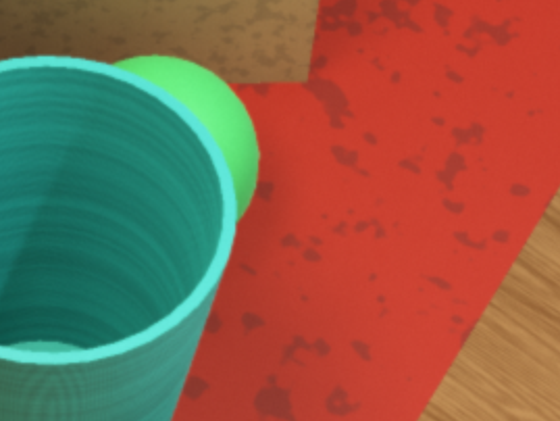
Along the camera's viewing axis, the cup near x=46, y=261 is 81 cm out.
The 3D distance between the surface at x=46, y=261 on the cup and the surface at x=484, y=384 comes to 83 cm.
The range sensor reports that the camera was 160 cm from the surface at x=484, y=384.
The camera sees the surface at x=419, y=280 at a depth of 85 cm.
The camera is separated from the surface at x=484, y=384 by 160 cm.
